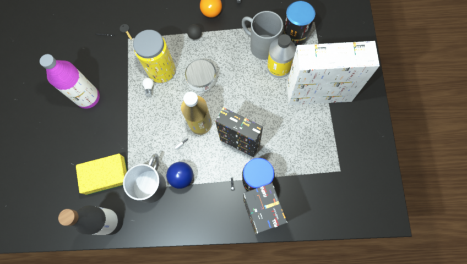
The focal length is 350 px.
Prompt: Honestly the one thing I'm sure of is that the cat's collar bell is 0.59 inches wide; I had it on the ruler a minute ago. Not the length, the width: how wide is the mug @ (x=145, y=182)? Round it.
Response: 4 inches

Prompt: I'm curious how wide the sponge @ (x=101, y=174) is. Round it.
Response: 3 inches

